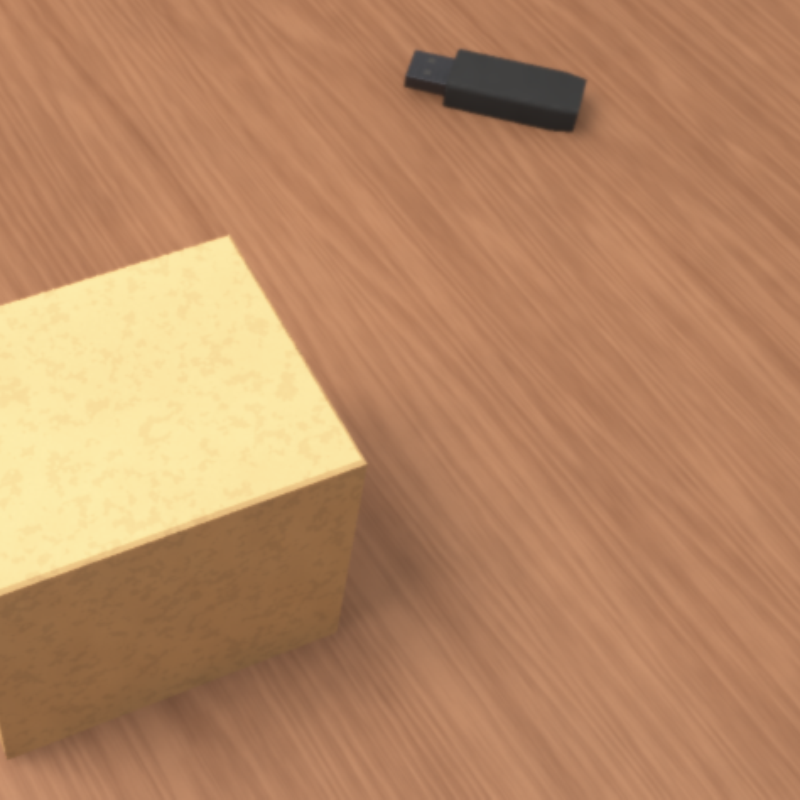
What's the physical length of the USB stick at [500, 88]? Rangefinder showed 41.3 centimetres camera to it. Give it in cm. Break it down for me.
Distance = 41.3 cm (your figure)
Endpoints: (409, 67), (580, 106)
Span in the image = √((580 − 409)² + (106 − 67)²) = 175 px
Focal length ≈ 1470 px
True span = distance × span in the image ÷ focal length = 41.3 × 175 ÷ 1470 = 4.9 cm
